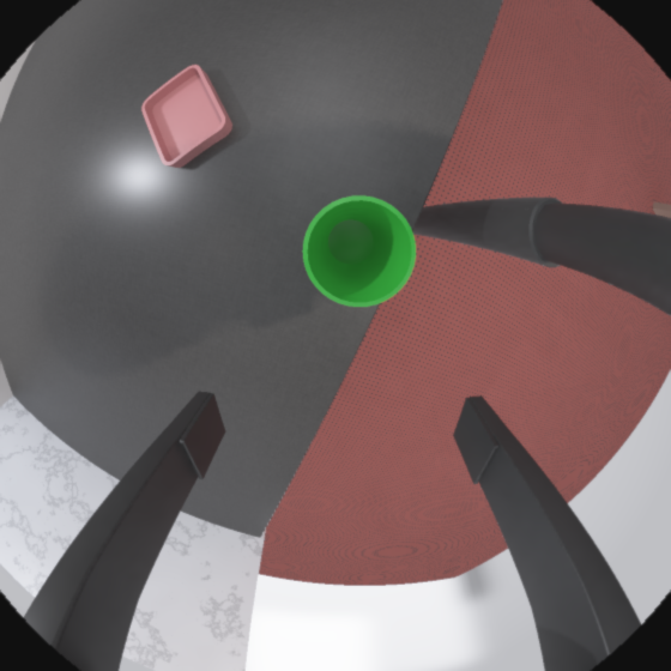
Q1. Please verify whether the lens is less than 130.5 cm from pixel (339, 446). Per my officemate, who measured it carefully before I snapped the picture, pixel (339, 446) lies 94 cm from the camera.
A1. Yes.

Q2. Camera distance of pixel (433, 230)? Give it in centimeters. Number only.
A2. 40.1

